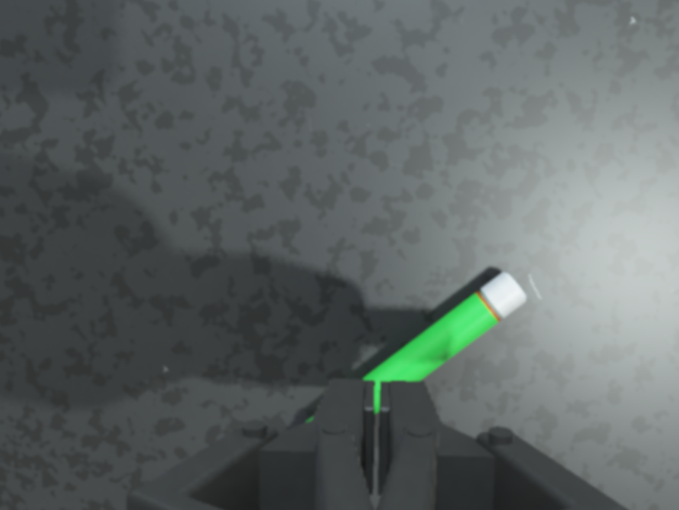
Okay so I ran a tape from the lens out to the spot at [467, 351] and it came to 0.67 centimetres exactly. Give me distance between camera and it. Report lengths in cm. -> 0.67 centimetres can't be right. It looks like about 17.8 centimetres.
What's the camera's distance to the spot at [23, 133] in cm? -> I'd estimate 17.9 centimetres.
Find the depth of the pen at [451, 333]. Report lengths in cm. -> Estimated at 16.7 centimetres.
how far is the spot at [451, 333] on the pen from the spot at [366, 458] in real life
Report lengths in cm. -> The distance is about 5.2 centimetres.
